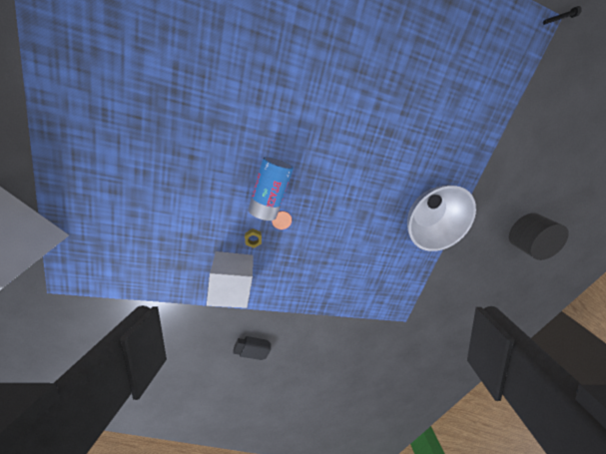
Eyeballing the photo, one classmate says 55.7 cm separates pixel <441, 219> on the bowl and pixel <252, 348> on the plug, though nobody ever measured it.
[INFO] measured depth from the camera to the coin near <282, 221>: 33.9 cm
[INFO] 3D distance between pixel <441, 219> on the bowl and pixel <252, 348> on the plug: 32.1 cm
